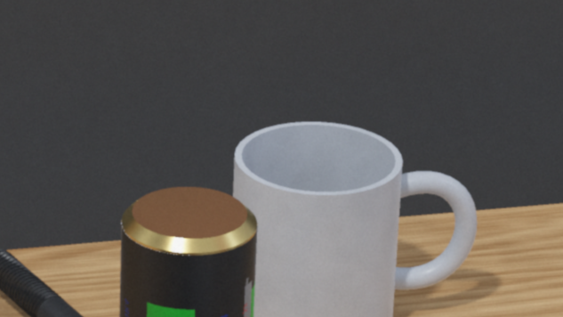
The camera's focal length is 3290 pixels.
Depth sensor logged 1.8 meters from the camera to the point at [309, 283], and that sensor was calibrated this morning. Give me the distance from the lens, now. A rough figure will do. 1.8 meters
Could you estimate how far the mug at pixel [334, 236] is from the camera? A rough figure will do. 1.8 meters
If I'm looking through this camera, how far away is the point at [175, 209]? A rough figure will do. 1.6 meters
